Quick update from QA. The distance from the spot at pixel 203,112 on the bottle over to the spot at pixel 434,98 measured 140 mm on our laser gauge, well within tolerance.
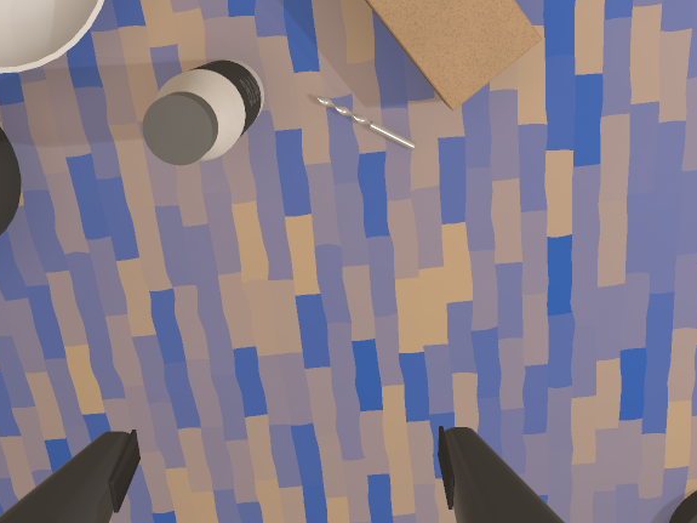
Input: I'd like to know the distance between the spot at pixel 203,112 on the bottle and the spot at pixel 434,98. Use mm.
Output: 140 mm
